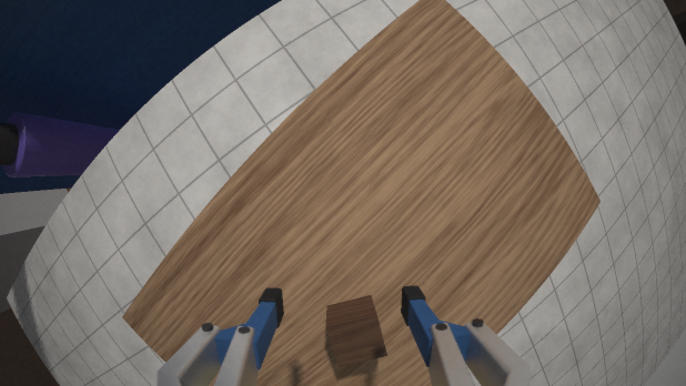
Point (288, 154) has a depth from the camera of 24.5 cm.
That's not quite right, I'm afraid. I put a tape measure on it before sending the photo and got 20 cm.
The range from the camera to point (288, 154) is 20 cm.
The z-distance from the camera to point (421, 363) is 21.4 cm.
